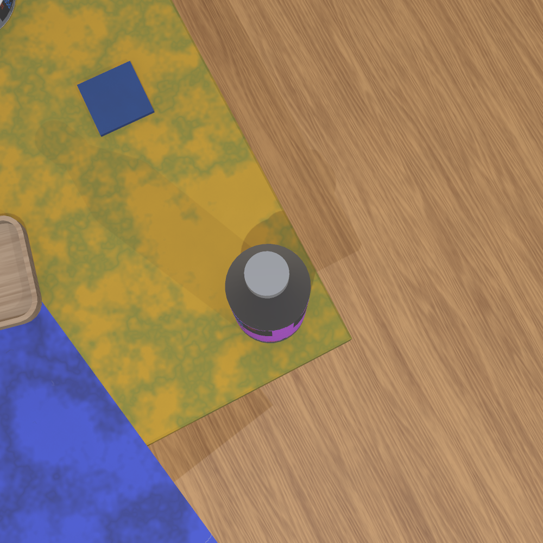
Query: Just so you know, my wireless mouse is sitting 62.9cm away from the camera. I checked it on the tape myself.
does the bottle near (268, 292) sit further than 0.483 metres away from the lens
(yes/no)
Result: Yes.
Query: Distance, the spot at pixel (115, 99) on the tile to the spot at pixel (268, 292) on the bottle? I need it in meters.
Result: 0.308 metres.
